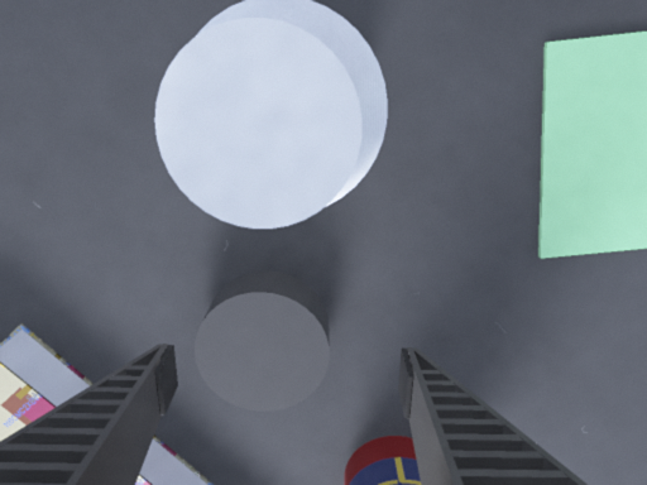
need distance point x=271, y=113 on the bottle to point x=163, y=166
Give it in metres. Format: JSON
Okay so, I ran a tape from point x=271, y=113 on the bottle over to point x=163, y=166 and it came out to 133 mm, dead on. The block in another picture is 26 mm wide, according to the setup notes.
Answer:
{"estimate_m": 0.133}
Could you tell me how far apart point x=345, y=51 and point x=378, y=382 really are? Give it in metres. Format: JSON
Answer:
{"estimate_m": 0.161}
